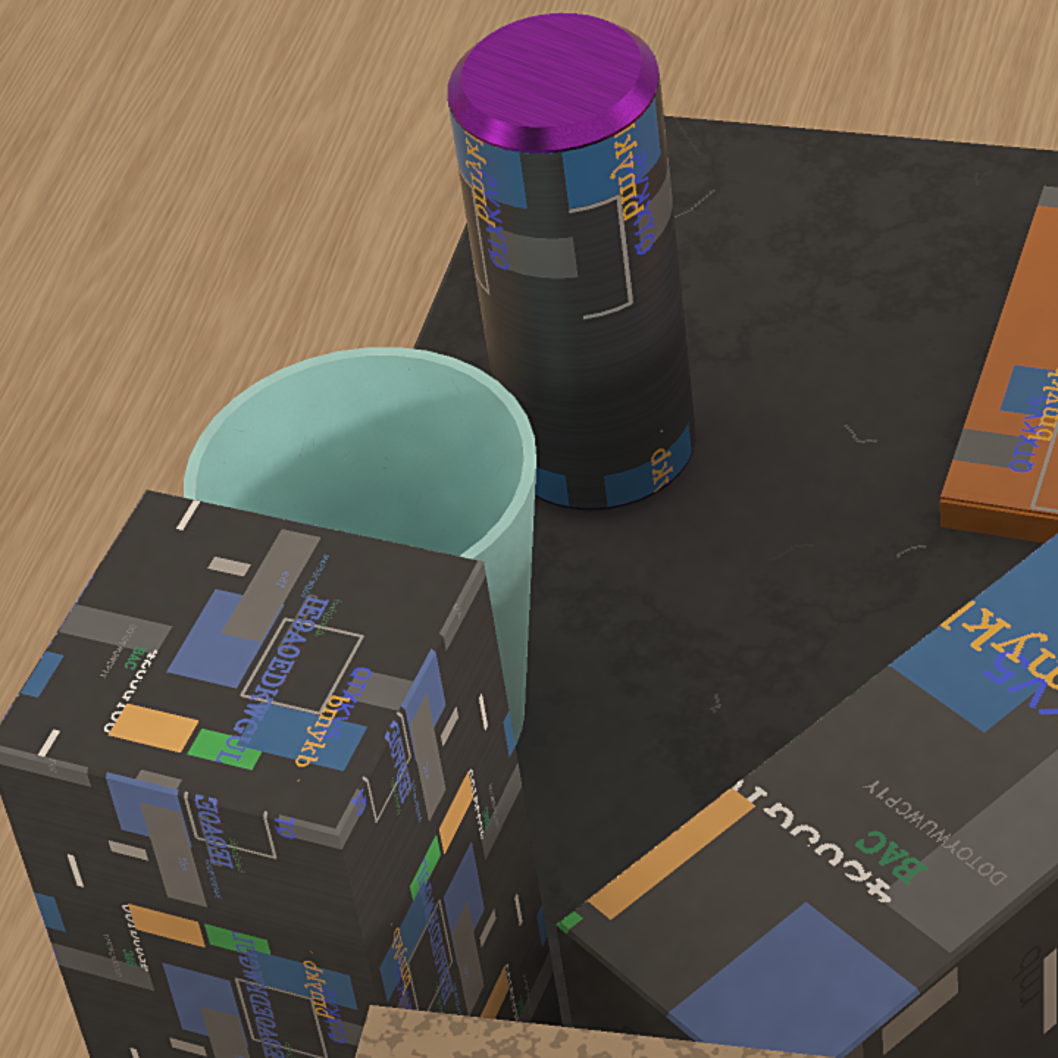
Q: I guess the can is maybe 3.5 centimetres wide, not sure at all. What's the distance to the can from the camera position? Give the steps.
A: True size: about 5.2 cm
Edge pixels: (476, 277), (676, 246)
Apparent size = sqrt((676 - 476)^2 + (277 - 246)^2) = 202 px
Focal length: about 3420 px
Distance from the camera = focal length * true size / apparent size = 3420 * 5.2 / 202 = 88.0 cm
